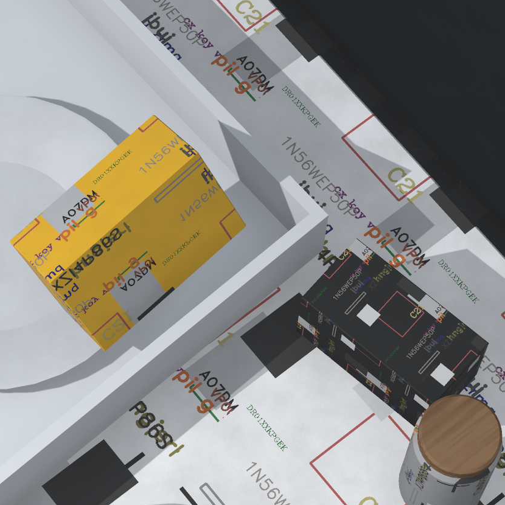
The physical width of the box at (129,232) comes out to 15 centimeters.
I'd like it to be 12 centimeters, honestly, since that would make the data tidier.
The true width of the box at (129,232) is 15 centimeters.
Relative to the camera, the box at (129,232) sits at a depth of 168 centimeters.
